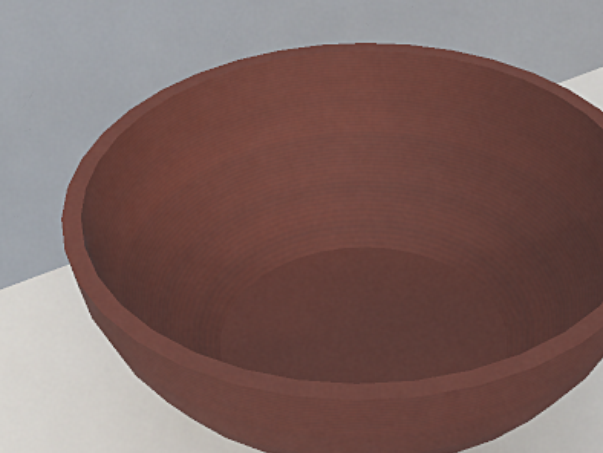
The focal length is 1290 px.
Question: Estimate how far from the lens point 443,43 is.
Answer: About 1.731 m.

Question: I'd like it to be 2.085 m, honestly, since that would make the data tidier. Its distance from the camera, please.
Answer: About 1.731 m.

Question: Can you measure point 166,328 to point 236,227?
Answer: About 0.03 m.

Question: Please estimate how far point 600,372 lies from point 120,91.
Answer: About 1.482 m.

